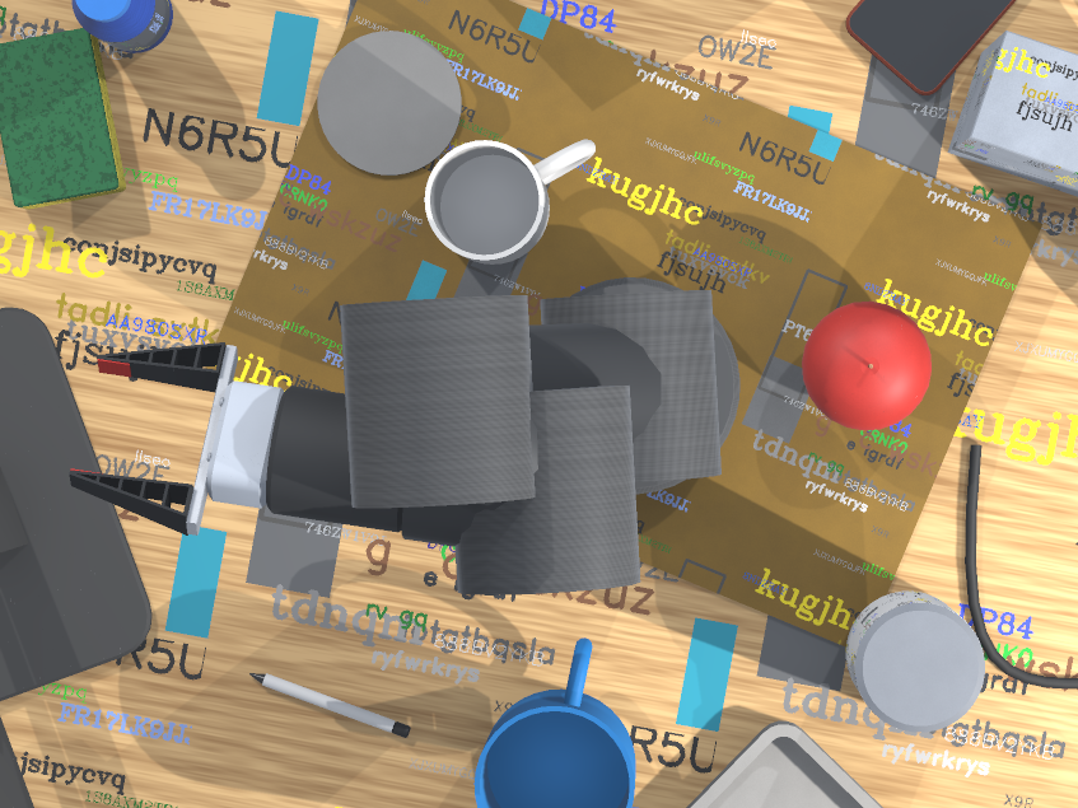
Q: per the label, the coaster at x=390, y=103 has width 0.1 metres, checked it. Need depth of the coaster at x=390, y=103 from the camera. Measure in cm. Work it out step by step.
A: True span = 10.0 cm (your figure)
Edge pixels: (326, 134), (453, 71)
Apparent span = √((453 - 326)² + (134 - 71)²) = 142 px
Focal length ≈ 3690 px
Distance = focal length × true span / apparent span = 3690 × 10.0 / 142 = 259.9 cm
